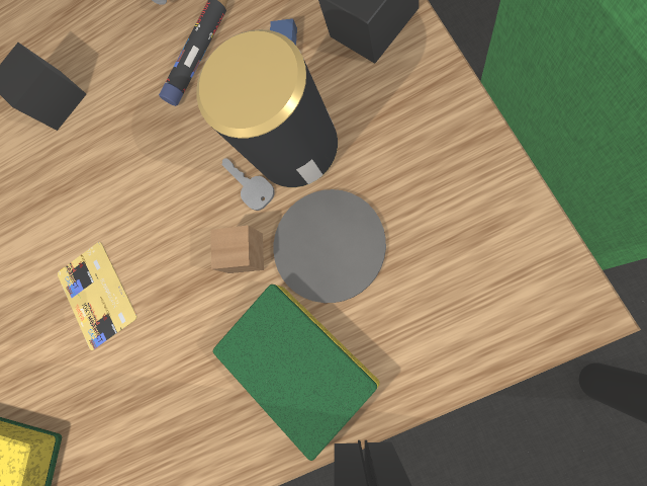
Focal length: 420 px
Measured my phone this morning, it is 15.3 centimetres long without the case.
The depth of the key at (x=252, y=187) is 36.4 centimetres.
